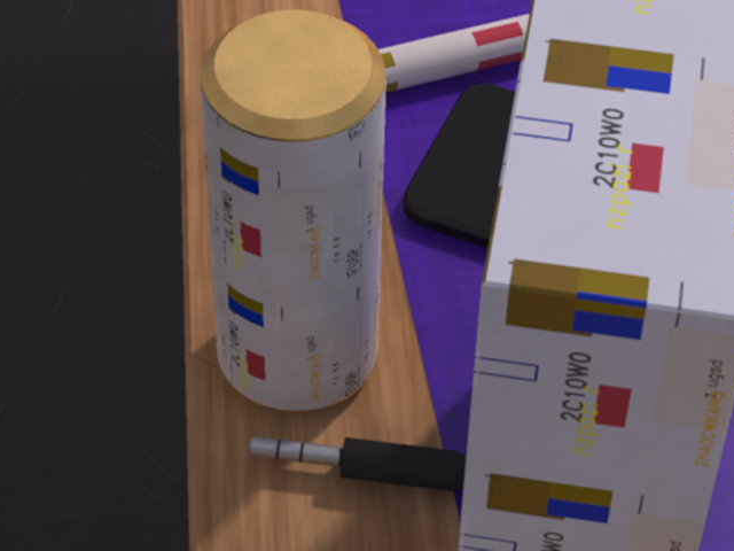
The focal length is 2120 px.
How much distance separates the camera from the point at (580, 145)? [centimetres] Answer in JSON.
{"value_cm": 47.8}
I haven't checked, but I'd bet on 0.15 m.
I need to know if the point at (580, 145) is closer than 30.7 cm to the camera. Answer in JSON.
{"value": false}
